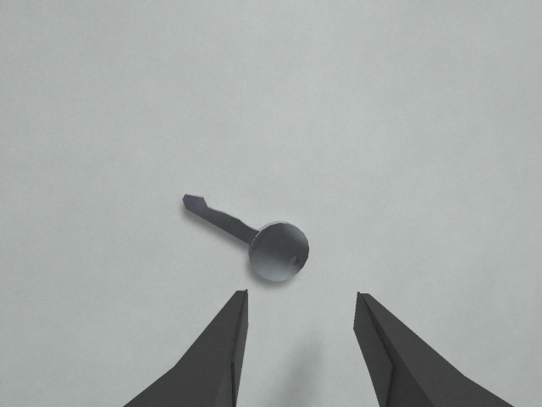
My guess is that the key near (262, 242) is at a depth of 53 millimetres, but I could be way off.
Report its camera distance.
113 millimetres.
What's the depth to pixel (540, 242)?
153 millimetres.
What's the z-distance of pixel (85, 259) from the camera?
102 millimetres.
